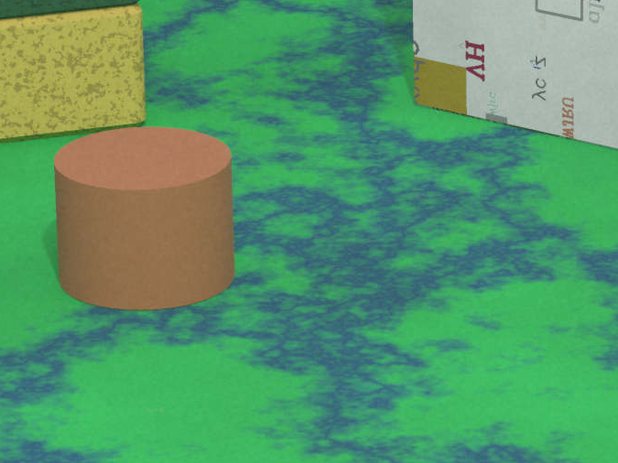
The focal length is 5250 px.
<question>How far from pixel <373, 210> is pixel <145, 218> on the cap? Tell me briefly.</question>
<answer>Roughly 3.1 inches in a straight line.</answer>
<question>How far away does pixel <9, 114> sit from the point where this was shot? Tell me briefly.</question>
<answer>Close to 48 inches.</answer>
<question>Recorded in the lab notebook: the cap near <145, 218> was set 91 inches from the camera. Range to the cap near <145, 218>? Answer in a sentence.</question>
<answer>That's 91 inches.</answer>
